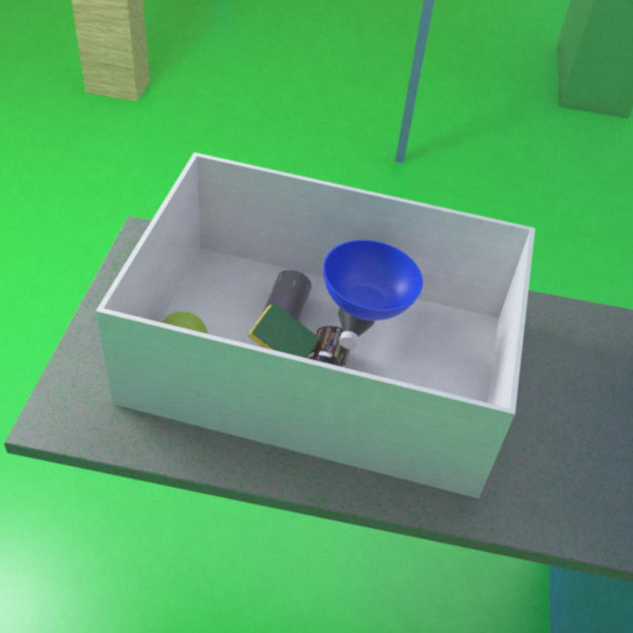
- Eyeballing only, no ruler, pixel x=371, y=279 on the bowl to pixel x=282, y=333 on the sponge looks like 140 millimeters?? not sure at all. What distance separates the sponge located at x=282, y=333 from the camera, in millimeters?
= 1329
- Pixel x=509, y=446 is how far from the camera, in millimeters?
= 1325
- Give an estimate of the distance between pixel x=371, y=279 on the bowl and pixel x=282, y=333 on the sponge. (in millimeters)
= 182
